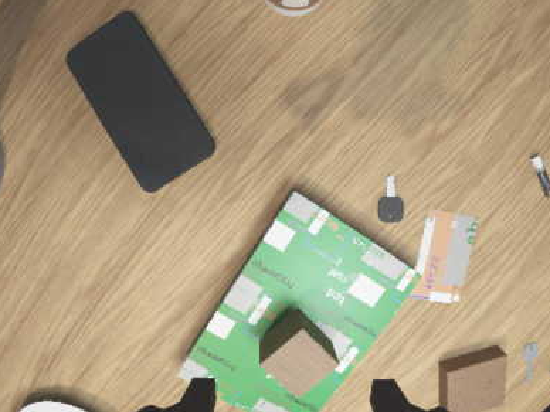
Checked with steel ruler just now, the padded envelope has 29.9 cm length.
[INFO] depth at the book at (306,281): 34.7 cm
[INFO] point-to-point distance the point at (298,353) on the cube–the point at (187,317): 11.9 cm
